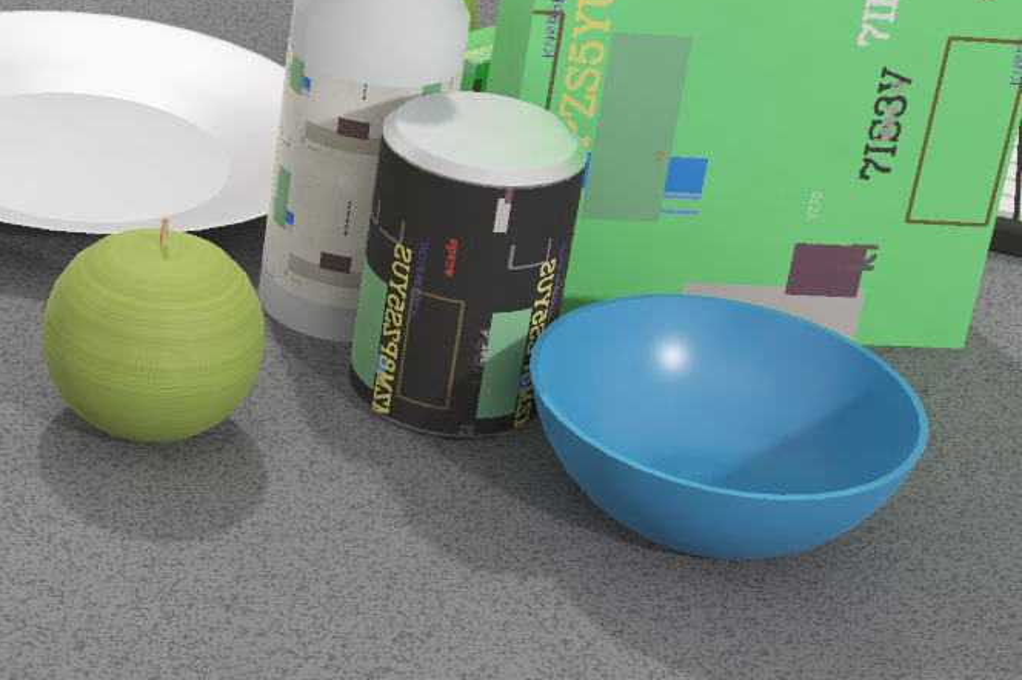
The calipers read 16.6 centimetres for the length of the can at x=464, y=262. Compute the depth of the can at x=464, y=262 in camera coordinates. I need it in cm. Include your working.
True size ≈ 16.6 cm (as stated)
Edge pixels: (442, 439), (491, 95)
Size in the image = √((491 − 442)² + (439 − 95)²) = 347 px
Focal length ≈ 2760 px
Depth = focal length × true size ÷ size in the image = 2760 × 16.6 ÷ 347 = 132.0 cm
